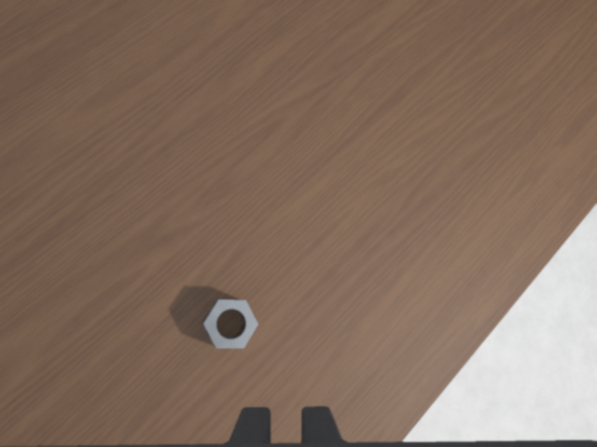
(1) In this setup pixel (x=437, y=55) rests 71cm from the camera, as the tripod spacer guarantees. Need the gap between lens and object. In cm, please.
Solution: 71cm
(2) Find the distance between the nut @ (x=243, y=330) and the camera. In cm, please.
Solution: 55.6cm
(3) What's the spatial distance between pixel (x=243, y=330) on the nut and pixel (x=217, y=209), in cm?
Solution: 14.5cm
